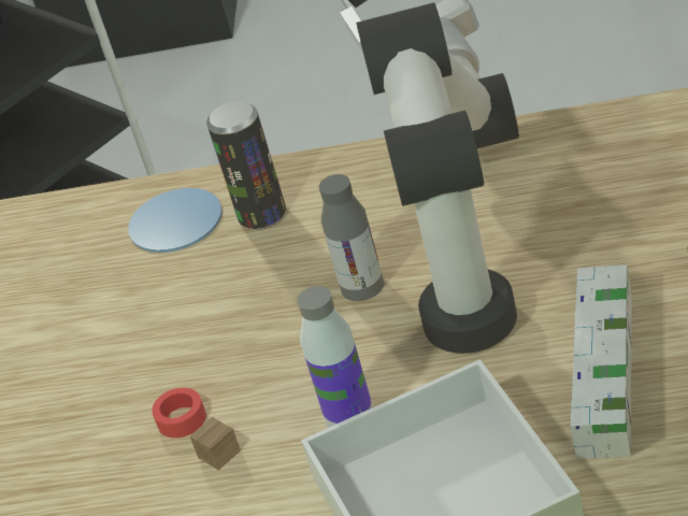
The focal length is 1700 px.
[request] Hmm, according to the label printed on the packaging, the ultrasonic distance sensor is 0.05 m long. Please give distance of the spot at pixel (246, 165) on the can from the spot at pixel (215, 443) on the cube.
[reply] That's roughly 0.33 m.
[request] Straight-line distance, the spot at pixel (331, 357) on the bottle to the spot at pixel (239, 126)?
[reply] Estimated: 0.33 m.
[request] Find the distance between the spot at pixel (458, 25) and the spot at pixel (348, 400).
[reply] 0.5 m
